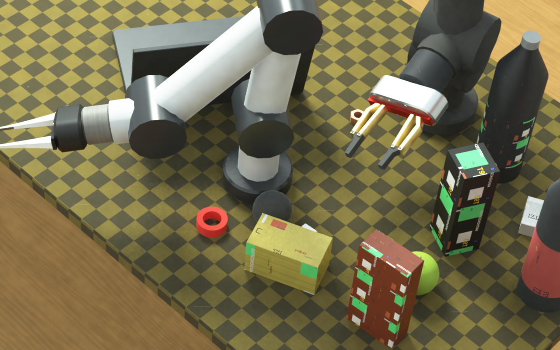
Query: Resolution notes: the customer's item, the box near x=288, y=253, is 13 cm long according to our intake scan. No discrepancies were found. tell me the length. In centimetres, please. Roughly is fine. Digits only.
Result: 13
